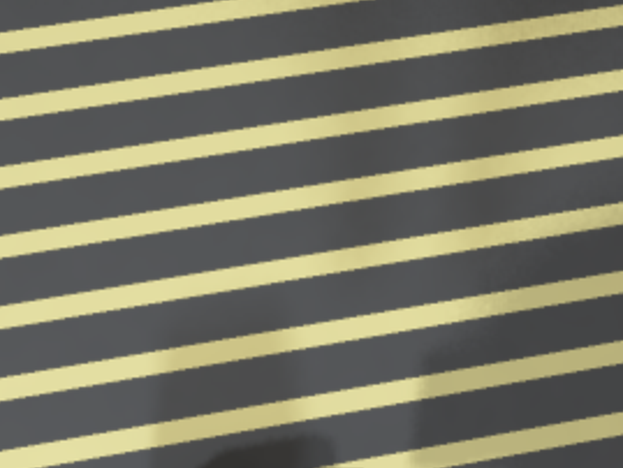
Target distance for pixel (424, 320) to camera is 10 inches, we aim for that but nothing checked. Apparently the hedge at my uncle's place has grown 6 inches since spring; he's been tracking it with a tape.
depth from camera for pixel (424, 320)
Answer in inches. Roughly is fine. around 8 inches
